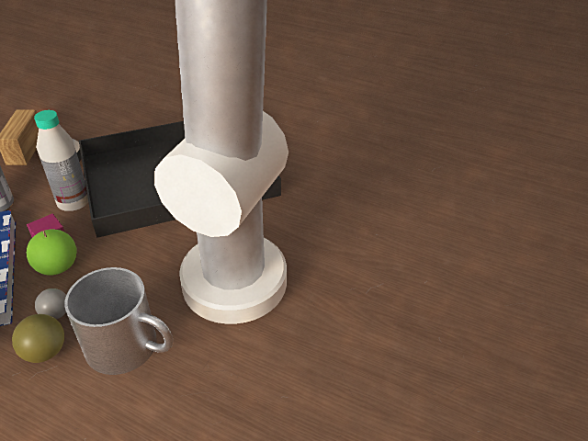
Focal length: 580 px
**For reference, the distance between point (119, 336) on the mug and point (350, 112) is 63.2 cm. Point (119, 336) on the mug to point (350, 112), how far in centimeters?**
63.2

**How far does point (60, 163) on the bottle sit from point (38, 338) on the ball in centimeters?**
27.5

